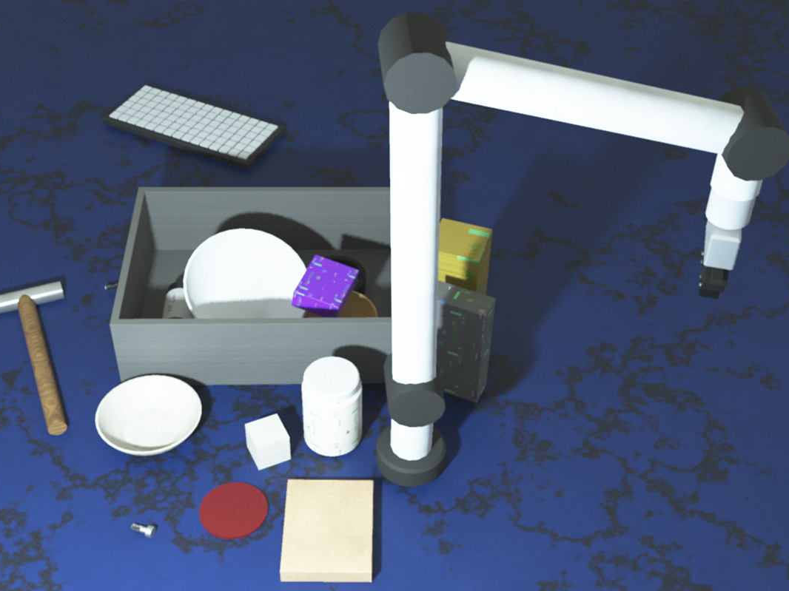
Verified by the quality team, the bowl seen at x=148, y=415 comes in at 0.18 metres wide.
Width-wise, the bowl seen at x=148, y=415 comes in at 0.18 metres.
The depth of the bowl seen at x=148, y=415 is 2.08 metres.
